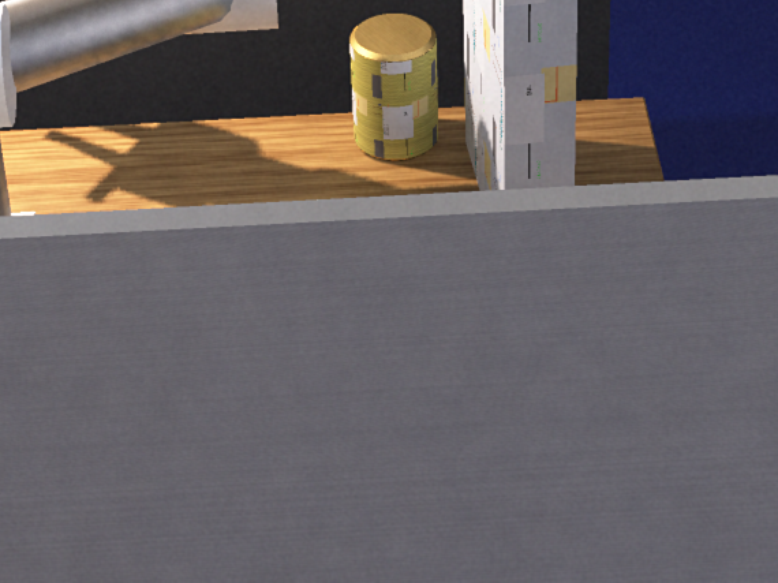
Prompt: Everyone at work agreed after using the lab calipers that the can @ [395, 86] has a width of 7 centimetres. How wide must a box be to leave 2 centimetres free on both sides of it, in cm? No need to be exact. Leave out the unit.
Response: 11

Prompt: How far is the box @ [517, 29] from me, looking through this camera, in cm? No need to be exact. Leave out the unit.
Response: 189

